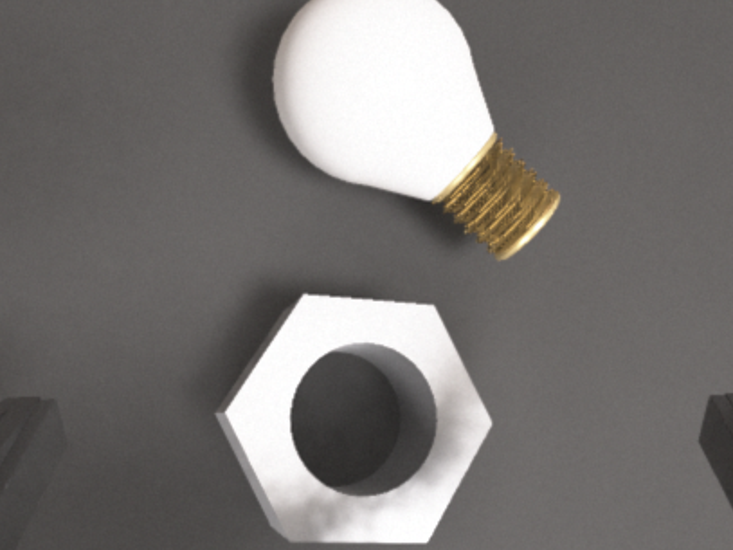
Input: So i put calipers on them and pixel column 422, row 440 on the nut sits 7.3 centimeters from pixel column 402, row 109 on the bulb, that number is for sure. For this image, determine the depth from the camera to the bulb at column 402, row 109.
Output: ~16.9 centimeters
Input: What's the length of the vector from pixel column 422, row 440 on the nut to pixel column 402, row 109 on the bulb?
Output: 7.3 centimeters
